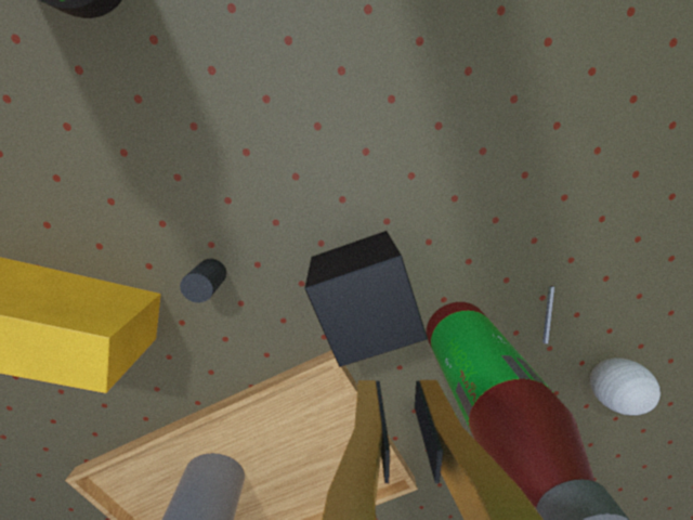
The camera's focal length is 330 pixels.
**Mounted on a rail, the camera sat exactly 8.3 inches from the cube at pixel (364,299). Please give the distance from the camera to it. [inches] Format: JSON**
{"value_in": 8.3}

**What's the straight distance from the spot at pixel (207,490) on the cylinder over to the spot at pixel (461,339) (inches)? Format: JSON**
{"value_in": 10.5}

